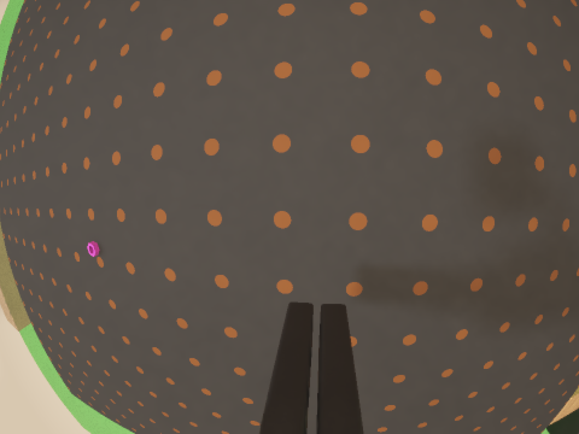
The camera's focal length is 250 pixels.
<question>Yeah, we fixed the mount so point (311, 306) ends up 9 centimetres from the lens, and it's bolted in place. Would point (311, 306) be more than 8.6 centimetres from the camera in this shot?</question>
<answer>yes</answer>
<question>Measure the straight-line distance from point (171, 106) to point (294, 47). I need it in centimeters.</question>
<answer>7.8</answer>
